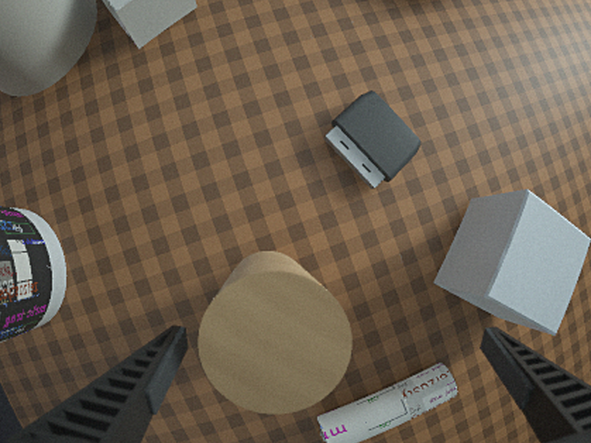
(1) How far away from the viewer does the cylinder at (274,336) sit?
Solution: 9 centimetres.
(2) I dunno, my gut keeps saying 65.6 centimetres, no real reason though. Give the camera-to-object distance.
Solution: 9 centimetres.
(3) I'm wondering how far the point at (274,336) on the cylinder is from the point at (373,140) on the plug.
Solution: 11.5 centimetres.
